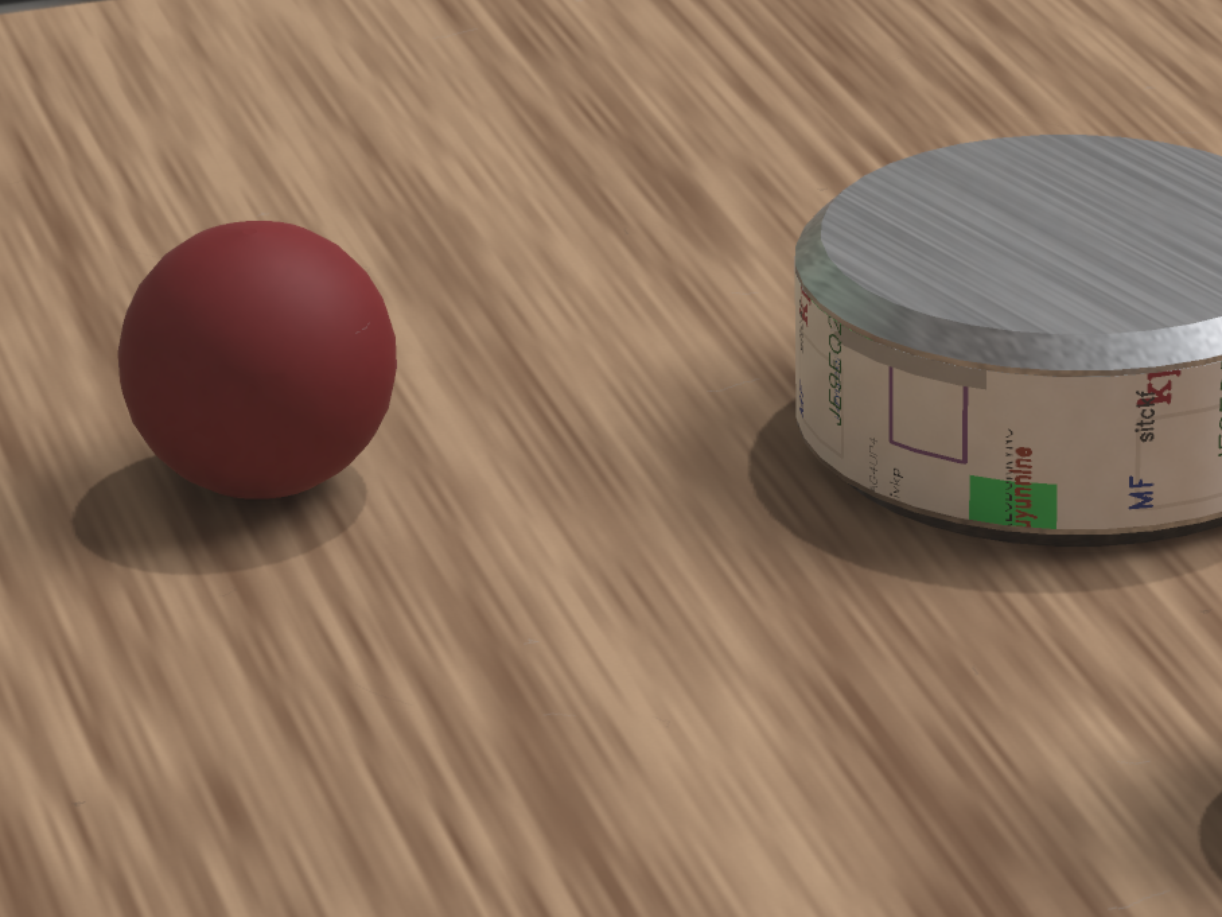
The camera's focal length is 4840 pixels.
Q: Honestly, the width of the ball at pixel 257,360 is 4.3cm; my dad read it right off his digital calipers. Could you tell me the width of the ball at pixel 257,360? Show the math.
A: True span = 4.3 cm, as given
No estimate is needed, so the answer is 4.3 cm.
